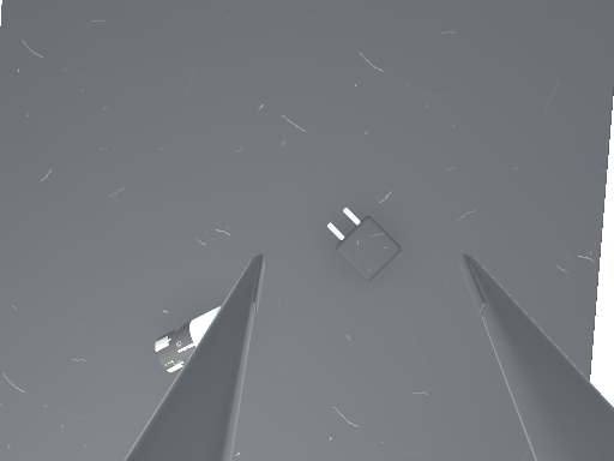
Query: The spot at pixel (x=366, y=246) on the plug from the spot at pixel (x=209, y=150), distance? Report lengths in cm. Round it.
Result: about 17cm
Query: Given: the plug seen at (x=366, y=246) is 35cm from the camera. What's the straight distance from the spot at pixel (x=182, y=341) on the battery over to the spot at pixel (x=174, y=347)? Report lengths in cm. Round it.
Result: about 1cm
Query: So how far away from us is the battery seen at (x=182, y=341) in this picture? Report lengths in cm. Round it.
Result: about 35cm
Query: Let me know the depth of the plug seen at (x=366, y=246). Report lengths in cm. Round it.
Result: 35cm
